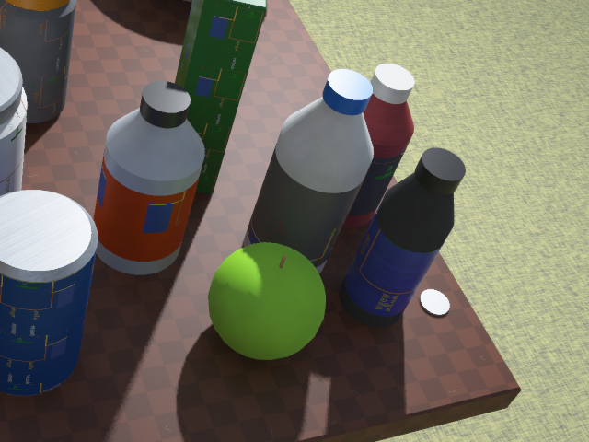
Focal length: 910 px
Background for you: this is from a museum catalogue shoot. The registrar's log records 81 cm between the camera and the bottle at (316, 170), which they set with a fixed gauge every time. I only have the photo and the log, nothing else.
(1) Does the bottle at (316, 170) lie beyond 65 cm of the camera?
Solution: yes
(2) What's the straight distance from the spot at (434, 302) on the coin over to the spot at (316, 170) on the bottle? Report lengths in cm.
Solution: around 23 cm
